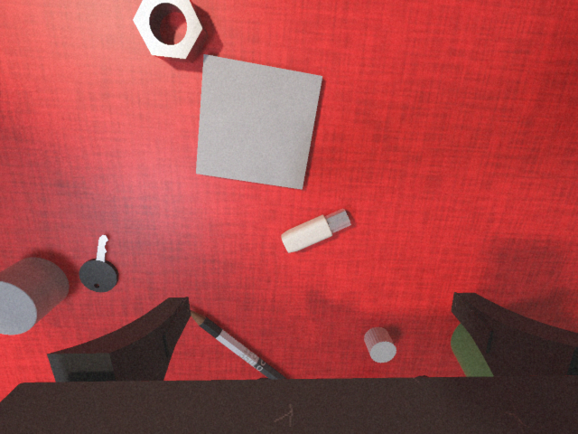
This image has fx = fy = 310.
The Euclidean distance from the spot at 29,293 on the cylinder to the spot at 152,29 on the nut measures 7.2 inches.
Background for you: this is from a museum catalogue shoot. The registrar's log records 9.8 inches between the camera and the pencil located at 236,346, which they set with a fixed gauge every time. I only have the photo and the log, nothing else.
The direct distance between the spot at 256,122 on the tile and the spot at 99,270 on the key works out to 6.3 inches.
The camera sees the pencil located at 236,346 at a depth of 9.8 inches.
